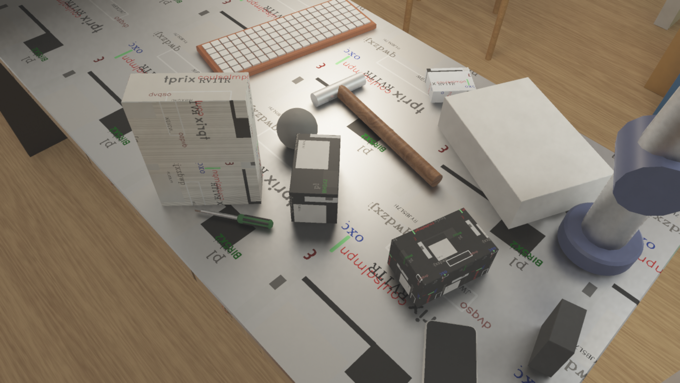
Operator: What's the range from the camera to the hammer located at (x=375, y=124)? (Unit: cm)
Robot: 90.6
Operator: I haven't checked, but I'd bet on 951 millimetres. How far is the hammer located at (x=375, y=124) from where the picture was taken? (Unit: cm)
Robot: 90.6
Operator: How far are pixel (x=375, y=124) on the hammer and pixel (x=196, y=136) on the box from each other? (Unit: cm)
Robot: 33.1
